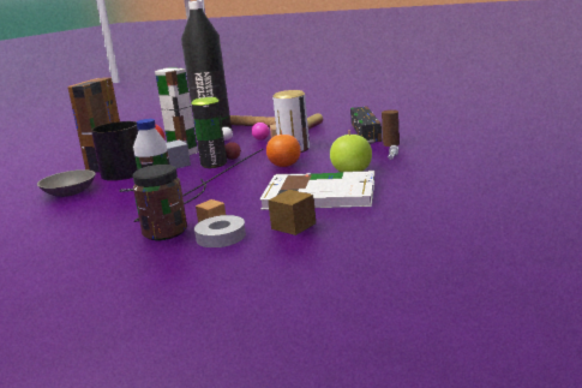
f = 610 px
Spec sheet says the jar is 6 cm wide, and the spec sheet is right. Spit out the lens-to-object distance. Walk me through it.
True span ≈ 6.0 cm (given)
Edges: (137, 206), (182, 198)
Apparent span = √((182 − 137)² + (206 − 198)²) = 46 px
Depth = focal length × true span ÷ apparent span = 610 × 6.0 ÷ 46 = 79.6 cm
